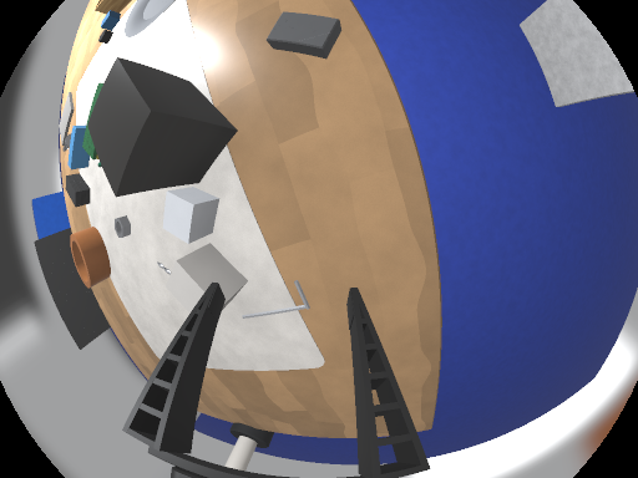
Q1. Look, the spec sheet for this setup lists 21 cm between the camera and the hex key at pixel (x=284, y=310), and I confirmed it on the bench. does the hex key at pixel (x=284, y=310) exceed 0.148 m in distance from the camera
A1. yes

